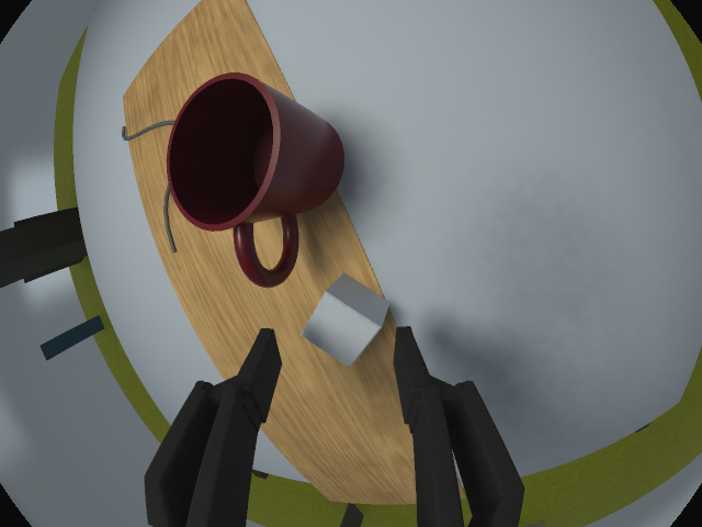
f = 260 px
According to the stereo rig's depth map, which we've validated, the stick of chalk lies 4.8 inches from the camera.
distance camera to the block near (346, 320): 5.6 inches
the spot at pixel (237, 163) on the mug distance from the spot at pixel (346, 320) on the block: 4.9 inches
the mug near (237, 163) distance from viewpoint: 6 inches
